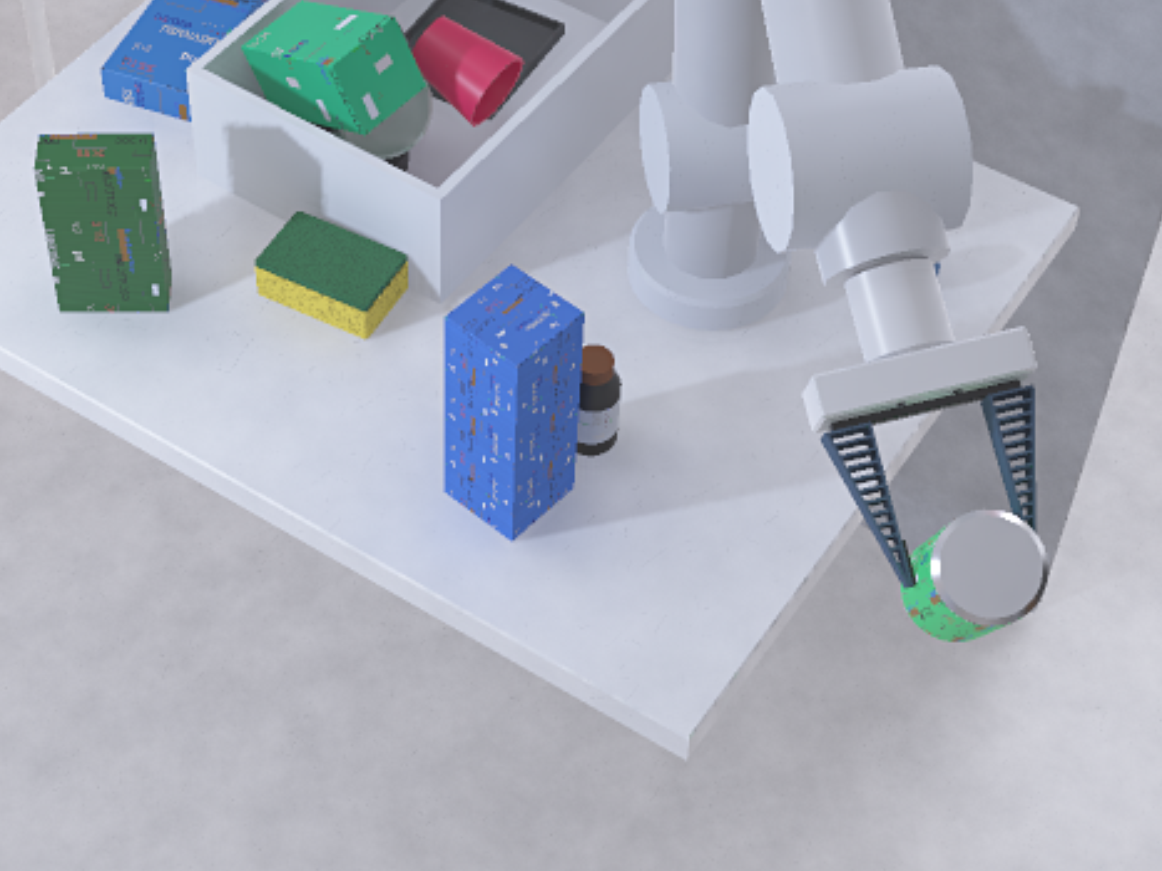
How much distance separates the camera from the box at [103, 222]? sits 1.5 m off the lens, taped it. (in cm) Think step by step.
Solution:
Distance ≈ 150.0 cm (from the question)
No estimate is needed, so the answer is 150.0 cm.
